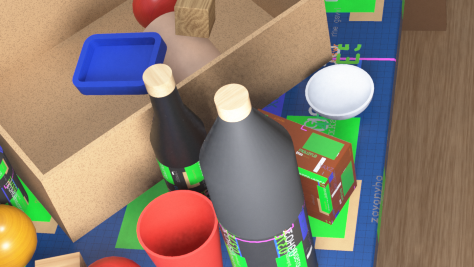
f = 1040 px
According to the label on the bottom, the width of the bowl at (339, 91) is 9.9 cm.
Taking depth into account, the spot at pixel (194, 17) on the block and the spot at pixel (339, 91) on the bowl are 24.3 cm apart.
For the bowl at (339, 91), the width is 9.9 cm.
